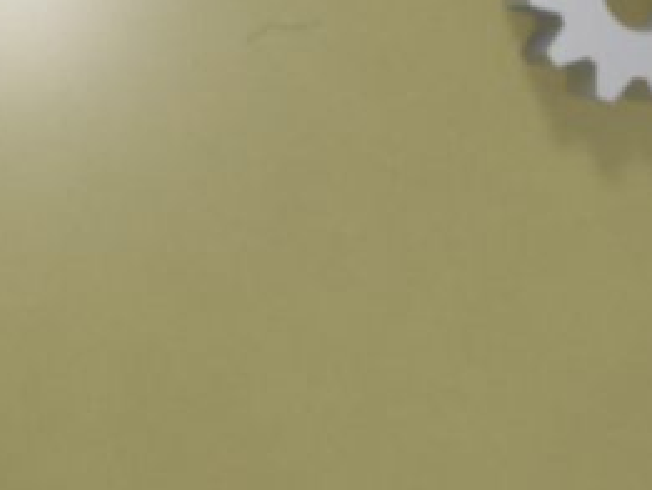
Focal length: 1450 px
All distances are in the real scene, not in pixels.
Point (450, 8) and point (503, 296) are 0.041 m apart.
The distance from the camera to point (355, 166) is 0.205 m.
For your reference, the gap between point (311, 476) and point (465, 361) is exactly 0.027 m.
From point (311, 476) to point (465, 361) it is 0.027 m.
